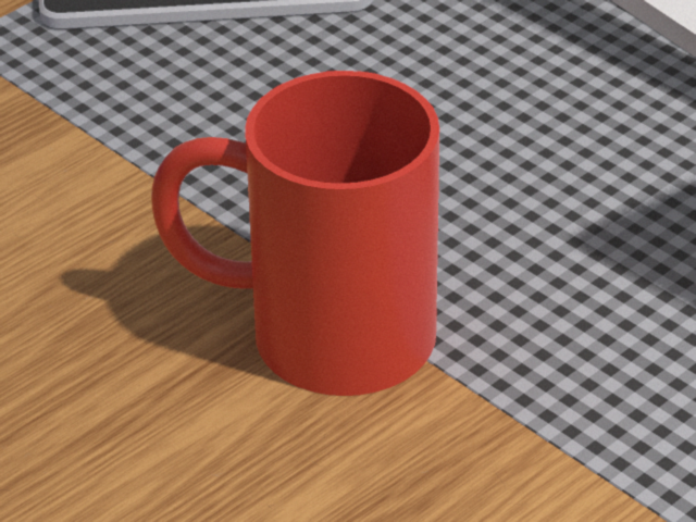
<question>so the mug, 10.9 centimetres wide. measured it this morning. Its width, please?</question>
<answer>10.9 centimetres</answer>
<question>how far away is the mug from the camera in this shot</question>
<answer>Roughly 85.2 centimetres</answer>
